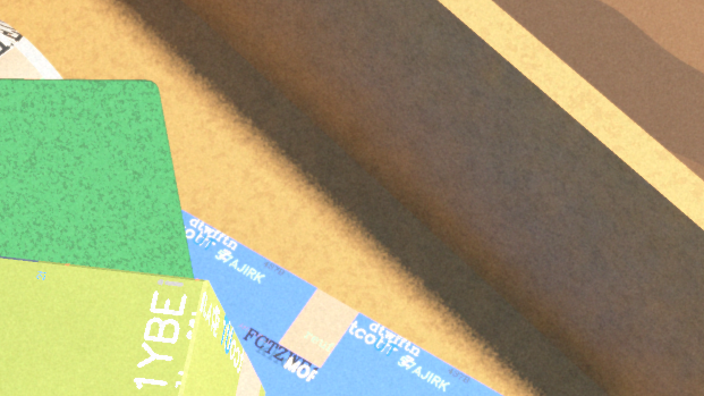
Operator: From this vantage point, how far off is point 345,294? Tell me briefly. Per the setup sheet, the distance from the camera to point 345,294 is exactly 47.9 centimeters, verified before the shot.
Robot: 47.9 centimeters from the camera.
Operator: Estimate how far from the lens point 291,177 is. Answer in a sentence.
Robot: It's 49.4 centimeters away.
